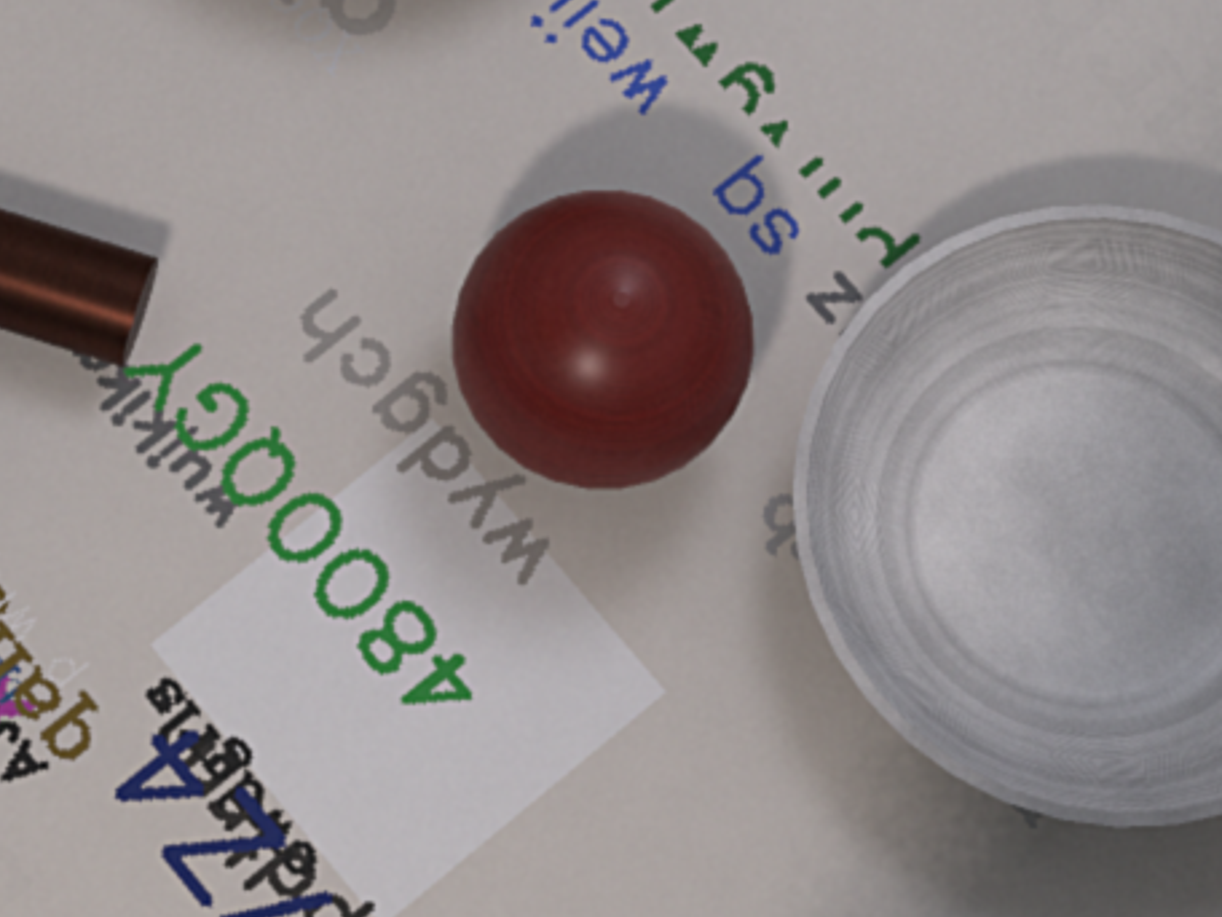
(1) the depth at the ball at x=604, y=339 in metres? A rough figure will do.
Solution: 0.77 metres or so.
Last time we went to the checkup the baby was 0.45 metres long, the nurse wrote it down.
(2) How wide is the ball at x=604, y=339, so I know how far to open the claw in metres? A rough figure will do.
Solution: Looks like 0.06 metres.
